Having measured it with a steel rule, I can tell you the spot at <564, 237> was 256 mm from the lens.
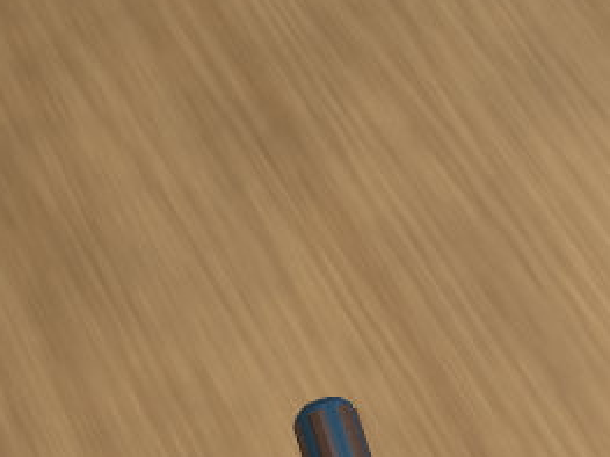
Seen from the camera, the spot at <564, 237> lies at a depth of 256 mm.
